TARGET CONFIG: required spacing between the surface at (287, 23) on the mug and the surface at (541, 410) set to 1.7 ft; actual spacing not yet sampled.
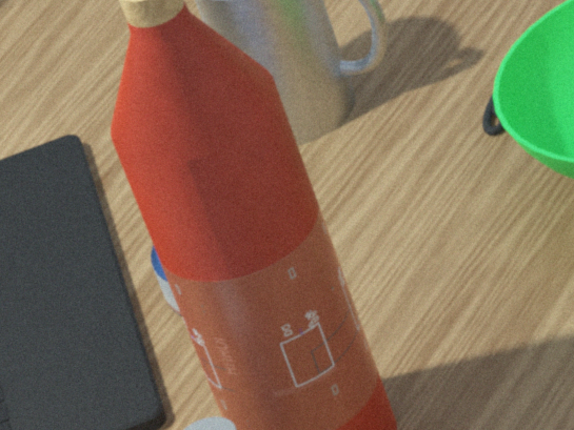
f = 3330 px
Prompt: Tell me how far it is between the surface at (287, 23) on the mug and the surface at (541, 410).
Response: Between the surface at (287, 23) on the mug and the surface at (541, 410), the distance is 1.1 ft.

